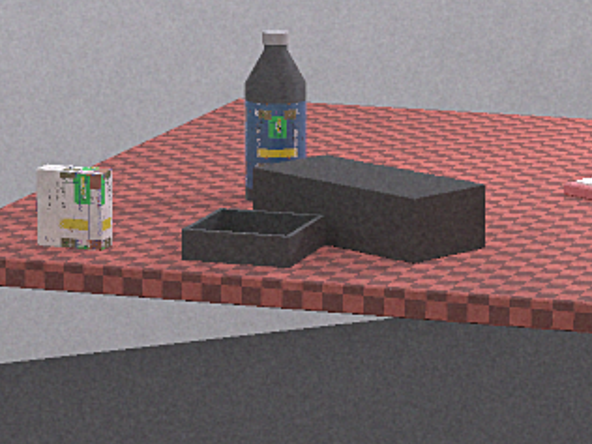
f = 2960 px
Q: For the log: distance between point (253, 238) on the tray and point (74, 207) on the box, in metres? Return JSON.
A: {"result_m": 0.2}
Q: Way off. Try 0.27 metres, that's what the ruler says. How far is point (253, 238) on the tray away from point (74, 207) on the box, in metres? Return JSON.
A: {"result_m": 0.27}
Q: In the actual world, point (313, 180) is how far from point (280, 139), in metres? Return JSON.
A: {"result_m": 0.28}
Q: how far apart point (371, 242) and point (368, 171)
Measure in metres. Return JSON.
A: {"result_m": 0.15}
